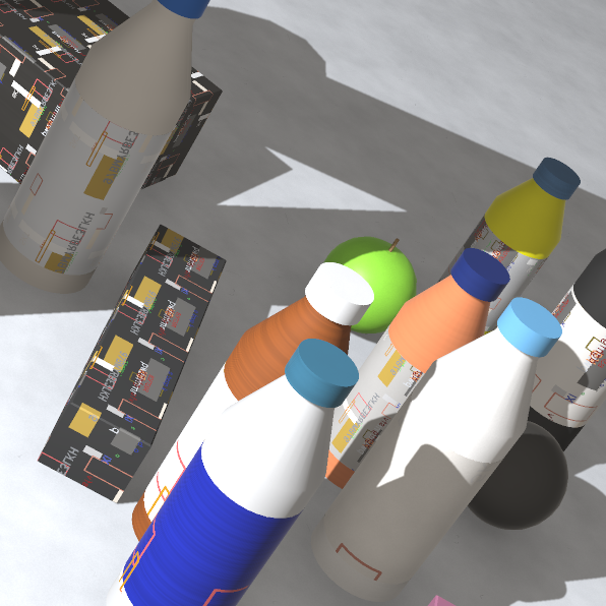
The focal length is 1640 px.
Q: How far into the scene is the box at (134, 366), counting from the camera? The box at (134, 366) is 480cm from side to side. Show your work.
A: 480cm can't be right, so I'll go by the picture.
True size ≈ 4.8 cm
Edges: (96, 342), (176, 383)
Size in the image = √((176 - 96)² + (383 - 342)²) = 90 px
Distance = focal length · true size / size in the image = 1640 · 4.8 / 90 = 87.5 cm
